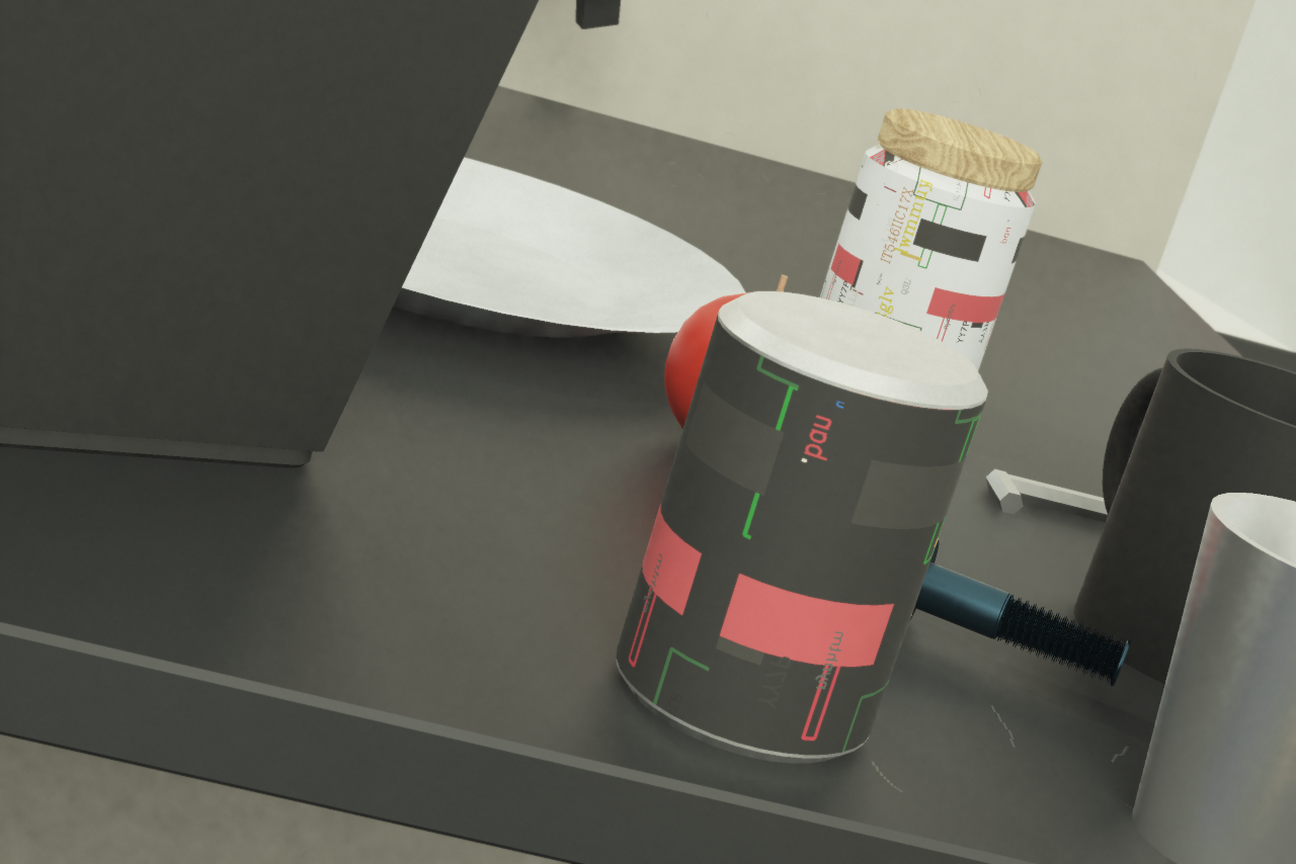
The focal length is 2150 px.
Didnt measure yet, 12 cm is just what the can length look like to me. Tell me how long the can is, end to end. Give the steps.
Distance ≈ 57.5 cm
Edge pixels: (721, 747), (867, 311)
Span in the image = √((867 - 721)² + (747 - 311)²) = 460 px
Physical span = distance × span in the image / focal length = 57.5 × 460 / 2150 = 12.3 cm
